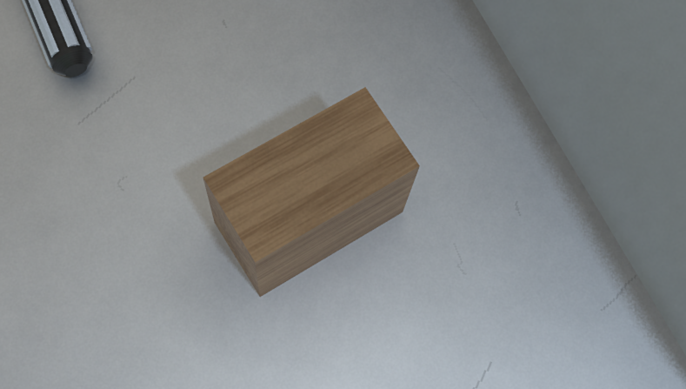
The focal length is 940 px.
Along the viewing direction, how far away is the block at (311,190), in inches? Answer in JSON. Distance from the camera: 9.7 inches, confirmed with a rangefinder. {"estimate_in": 9.7}
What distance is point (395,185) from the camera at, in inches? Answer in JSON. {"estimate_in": 10}
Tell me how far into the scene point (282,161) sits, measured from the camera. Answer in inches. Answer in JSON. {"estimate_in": 9.8}
